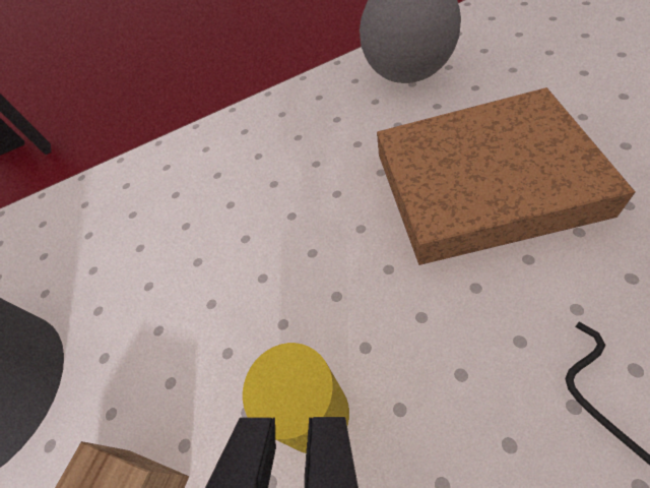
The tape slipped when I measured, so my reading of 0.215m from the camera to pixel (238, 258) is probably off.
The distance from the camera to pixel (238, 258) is 0.229m.
